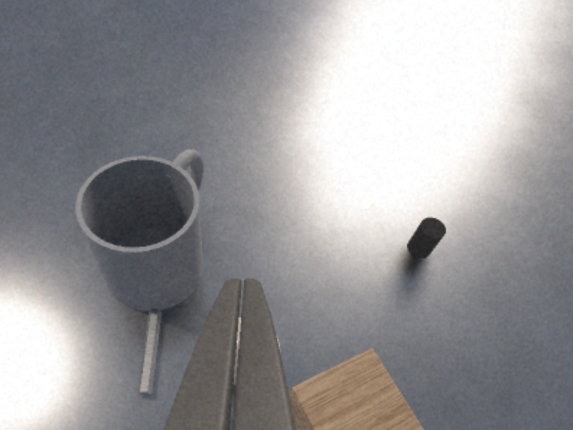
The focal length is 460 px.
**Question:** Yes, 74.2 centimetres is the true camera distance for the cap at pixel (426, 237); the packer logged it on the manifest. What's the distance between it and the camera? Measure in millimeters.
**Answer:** 742 mm

